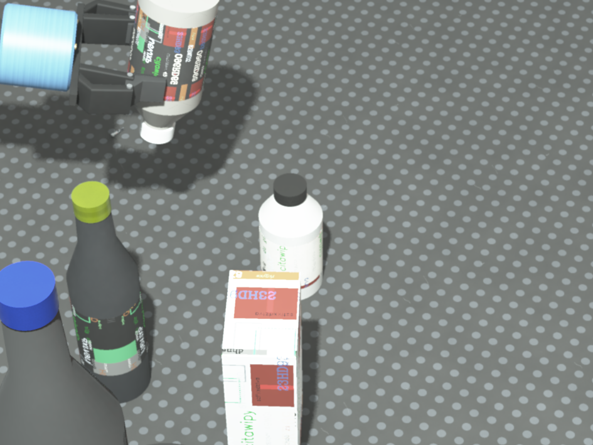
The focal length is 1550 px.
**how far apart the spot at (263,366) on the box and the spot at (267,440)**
The direct distance between the spot at (263,366) on the box and the spot at (267,440) works out to 9.6 cm.

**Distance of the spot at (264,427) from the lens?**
The spot at (264,427) sits 125 cm from the camera.

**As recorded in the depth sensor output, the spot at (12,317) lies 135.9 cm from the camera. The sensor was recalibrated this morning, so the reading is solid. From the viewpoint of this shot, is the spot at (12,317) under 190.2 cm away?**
yes

